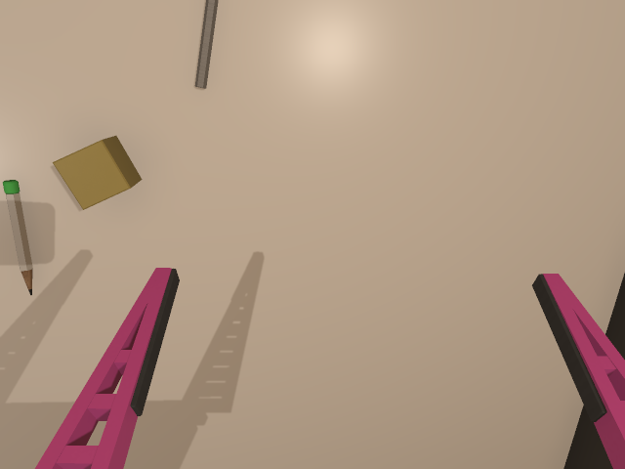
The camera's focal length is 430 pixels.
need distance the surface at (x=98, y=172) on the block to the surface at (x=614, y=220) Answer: Roughly 47 cm
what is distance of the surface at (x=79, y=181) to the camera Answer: Roughly 31 cm
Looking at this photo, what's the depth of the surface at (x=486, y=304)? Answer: Roughly 43.8 cm
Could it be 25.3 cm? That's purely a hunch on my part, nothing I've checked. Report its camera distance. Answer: Roughly 43.8 cm
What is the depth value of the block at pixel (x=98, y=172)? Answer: Roughly 31 cm
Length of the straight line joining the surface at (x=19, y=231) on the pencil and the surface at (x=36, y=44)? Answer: Roughly 14.1 cm
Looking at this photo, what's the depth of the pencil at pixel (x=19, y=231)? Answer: Roughly 34.2 cm
